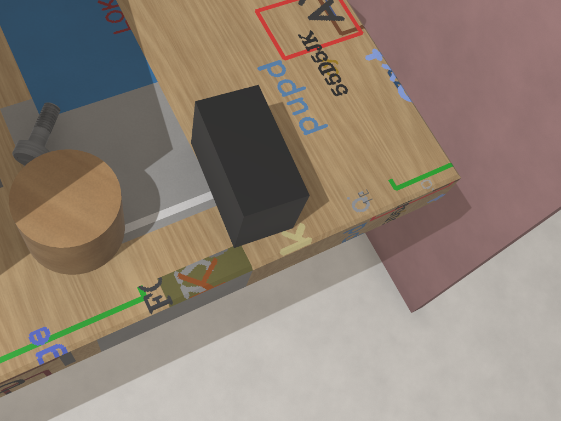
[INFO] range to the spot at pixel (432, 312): 1001 mm
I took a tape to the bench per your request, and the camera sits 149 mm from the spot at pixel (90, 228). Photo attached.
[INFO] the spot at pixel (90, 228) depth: 149 mm
